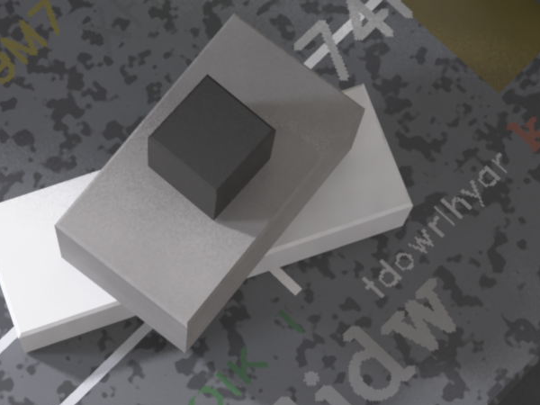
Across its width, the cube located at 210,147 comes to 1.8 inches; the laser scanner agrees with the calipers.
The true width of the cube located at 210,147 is 1.8 inches.
